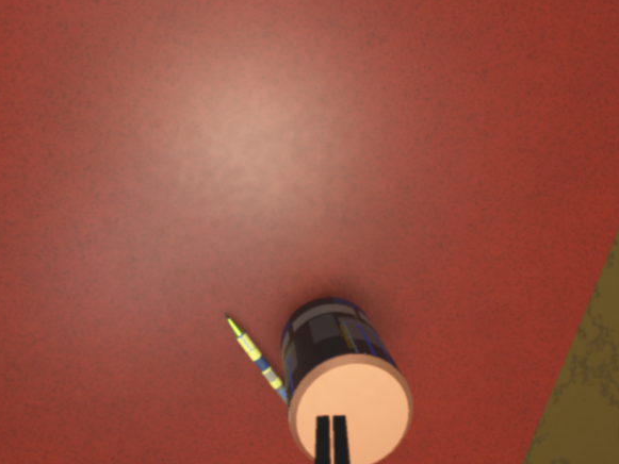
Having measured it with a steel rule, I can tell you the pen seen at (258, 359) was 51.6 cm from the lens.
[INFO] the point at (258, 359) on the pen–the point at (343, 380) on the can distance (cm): 15.7
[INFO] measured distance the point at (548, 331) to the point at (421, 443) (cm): 19.1
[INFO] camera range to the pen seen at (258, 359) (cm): 51.6
